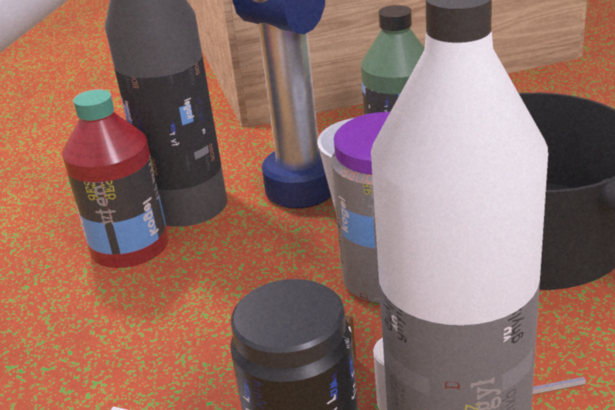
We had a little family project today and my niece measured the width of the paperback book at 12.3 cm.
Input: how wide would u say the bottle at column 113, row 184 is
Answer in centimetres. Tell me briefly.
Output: Close to 6.8 cm.
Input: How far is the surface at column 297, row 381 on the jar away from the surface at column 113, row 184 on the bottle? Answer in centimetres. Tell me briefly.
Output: Just about 33.1 cm.
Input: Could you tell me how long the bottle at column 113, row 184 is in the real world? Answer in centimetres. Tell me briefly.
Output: 15.4 cm.
